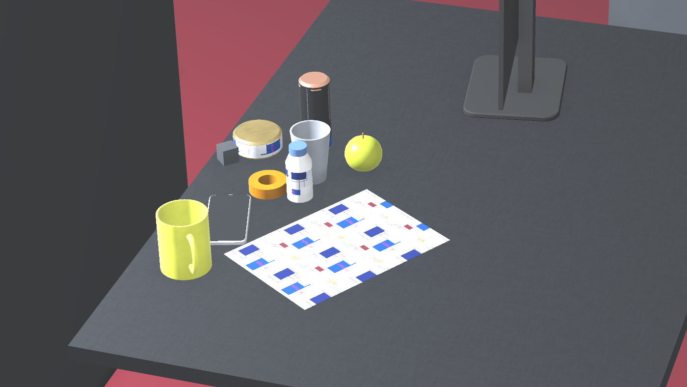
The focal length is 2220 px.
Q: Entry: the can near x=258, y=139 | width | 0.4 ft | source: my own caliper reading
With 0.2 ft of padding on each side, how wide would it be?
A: 0.8 ft.
